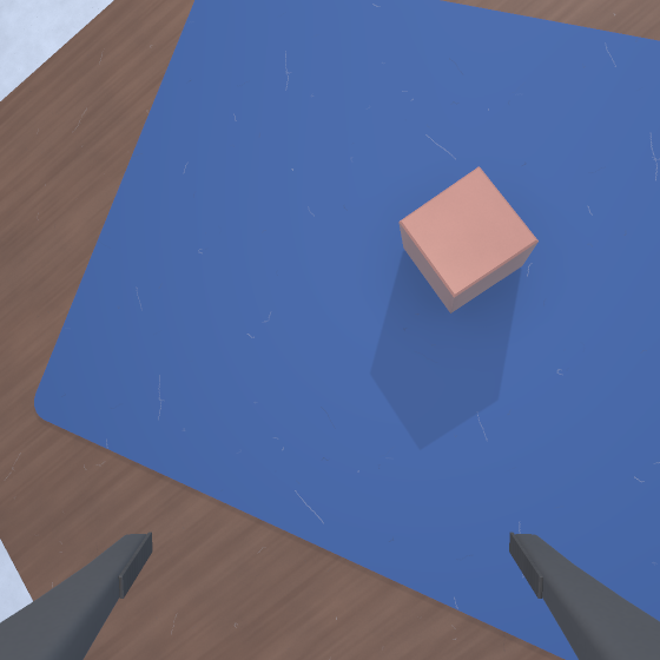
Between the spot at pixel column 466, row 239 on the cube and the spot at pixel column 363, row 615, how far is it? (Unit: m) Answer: ~0.21 m
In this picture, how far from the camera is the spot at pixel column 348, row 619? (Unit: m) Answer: ~0.285 m
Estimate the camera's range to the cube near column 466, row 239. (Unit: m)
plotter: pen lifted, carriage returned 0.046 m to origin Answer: ~0.251 m
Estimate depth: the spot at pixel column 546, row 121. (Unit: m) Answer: ~0.3 m
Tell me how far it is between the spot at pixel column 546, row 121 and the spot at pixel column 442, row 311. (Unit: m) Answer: ~0.127 m
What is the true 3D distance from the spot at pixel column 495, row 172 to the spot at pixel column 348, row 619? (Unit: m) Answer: ~0.268 m
